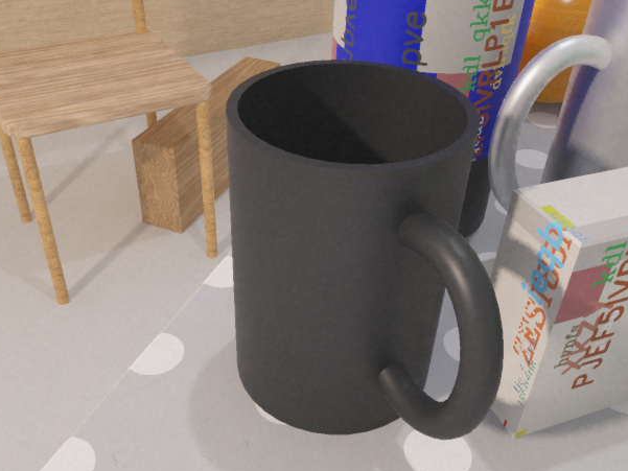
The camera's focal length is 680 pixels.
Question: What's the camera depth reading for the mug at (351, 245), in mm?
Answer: I'd estimate 167mm.

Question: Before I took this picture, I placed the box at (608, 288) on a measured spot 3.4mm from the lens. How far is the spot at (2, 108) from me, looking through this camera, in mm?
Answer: The camera is 1356mm from the spot at (2, 108).

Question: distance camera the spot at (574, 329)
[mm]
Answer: Somewhere near 188mm.

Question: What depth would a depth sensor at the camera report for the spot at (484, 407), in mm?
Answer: Roughly 159mm.

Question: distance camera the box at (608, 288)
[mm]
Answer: Roughly 182mm. The 3.4mm figure must have the wrong number or unit.

